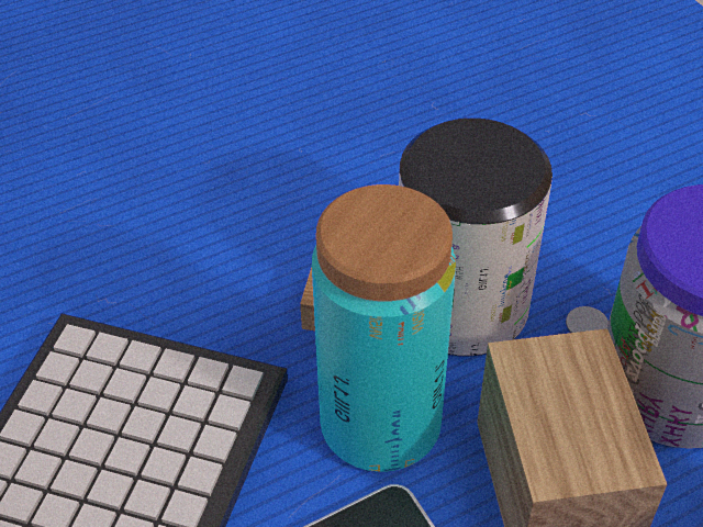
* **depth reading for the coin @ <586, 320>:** 59.8cm
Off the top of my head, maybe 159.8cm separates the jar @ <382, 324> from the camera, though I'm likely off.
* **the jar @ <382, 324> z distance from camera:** 44.6cm
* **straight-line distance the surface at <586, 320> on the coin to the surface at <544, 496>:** 16.7cm
